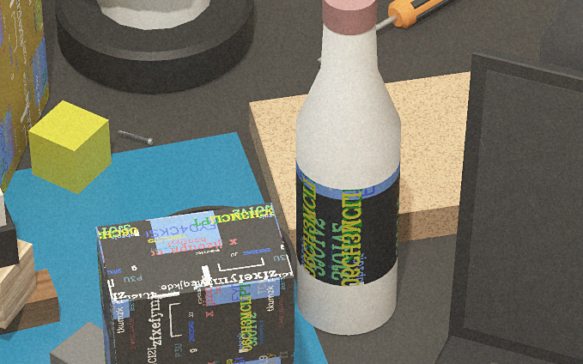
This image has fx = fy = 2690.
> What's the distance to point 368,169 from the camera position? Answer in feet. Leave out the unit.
5
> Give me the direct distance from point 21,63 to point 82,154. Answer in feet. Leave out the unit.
0.2
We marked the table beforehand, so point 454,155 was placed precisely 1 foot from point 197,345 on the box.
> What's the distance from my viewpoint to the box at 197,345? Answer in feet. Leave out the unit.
4.5
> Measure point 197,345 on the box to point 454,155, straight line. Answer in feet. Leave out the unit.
1
